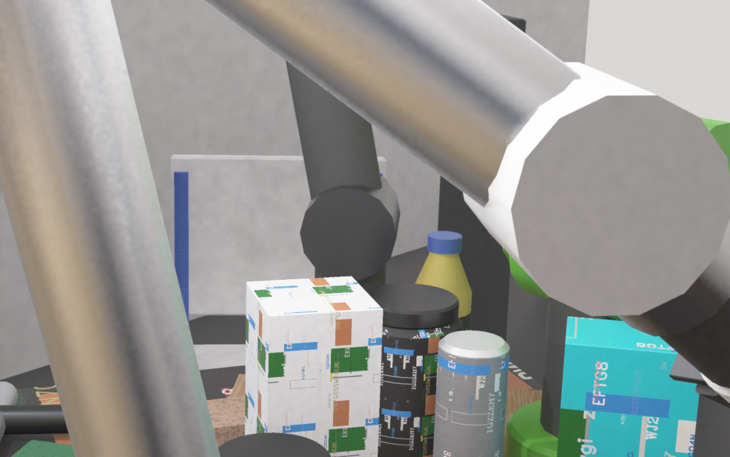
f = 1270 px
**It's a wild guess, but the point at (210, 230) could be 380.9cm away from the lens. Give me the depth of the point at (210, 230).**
250.2cm

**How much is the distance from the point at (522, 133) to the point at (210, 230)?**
207.4cm

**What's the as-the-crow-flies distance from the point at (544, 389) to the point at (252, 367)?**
30.7cm

